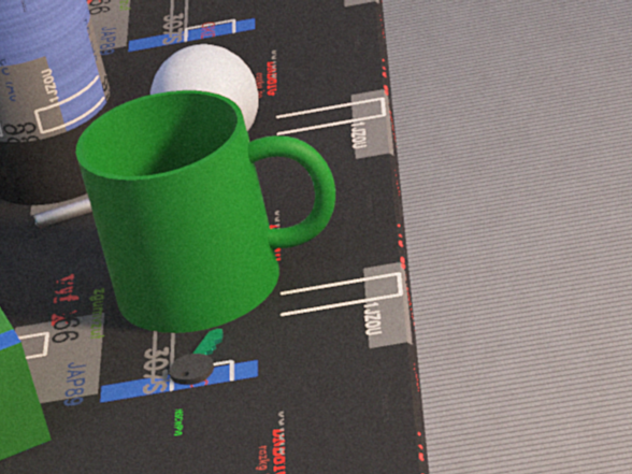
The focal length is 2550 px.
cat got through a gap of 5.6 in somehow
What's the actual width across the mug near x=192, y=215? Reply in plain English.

roughly 4.5 in

